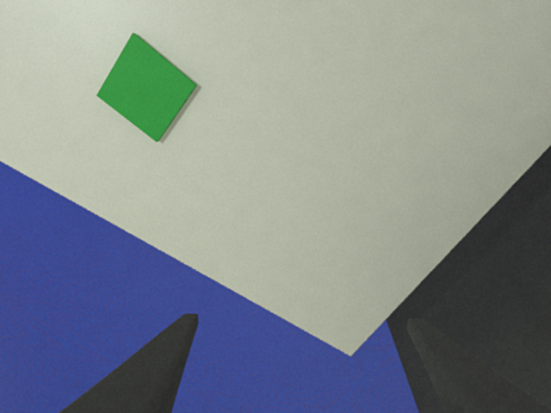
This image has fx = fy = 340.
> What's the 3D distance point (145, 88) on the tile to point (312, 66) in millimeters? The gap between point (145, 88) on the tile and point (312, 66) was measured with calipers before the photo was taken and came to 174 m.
It looks closer to 174 millimetres, so I'd double-check that 174 m.
